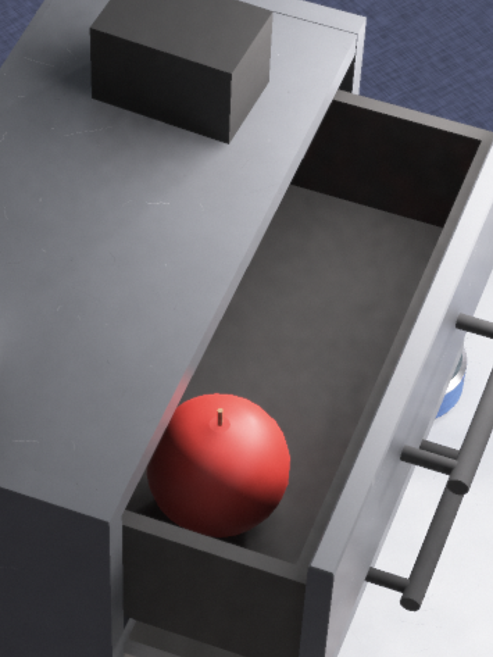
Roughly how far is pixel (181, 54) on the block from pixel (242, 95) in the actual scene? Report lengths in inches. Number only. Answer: 1.5
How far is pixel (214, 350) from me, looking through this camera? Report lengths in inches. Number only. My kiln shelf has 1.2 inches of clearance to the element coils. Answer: 44.5
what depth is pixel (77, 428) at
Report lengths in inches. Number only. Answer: 38
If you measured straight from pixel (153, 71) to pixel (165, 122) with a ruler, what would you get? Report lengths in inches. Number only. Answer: 1.2
